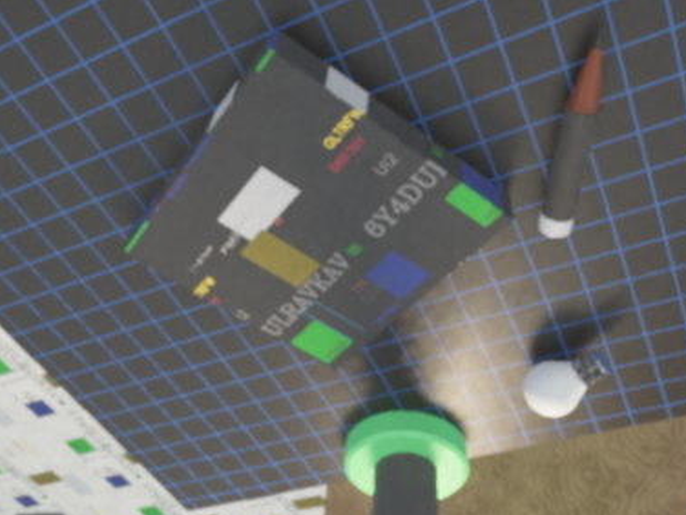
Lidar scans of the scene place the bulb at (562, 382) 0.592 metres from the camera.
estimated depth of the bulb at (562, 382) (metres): 0.592
